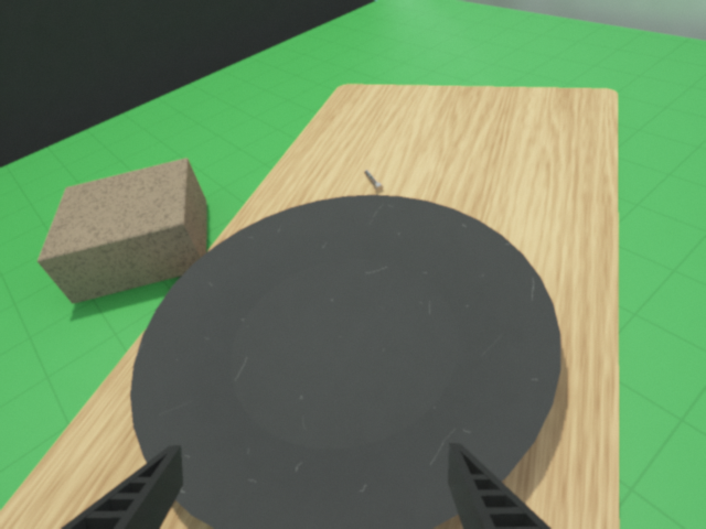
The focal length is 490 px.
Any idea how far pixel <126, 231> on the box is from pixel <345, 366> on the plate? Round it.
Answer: 7 inches
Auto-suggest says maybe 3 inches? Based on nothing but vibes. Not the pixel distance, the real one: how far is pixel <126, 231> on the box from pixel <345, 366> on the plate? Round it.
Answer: 7 inches
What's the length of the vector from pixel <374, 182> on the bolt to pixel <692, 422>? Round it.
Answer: 10 inches
